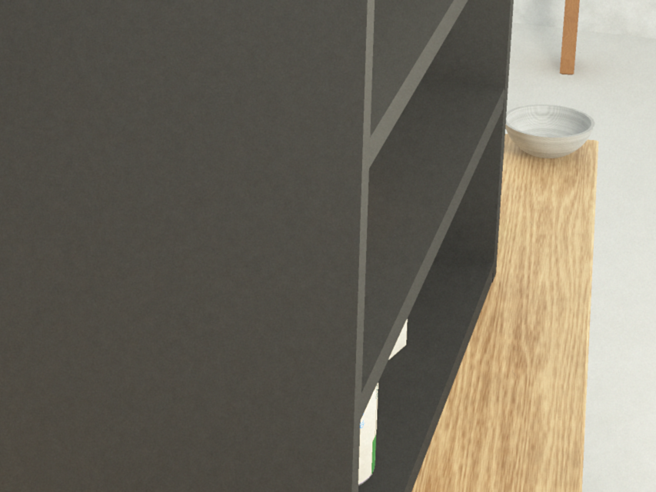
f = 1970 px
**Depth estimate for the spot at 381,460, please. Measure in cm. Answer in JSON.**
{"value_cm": 128.2}

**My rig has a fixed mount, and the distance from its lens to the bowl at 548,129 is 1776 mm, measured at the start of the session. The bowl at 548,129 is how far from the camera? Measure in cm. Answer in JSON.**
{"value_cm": 177.6}

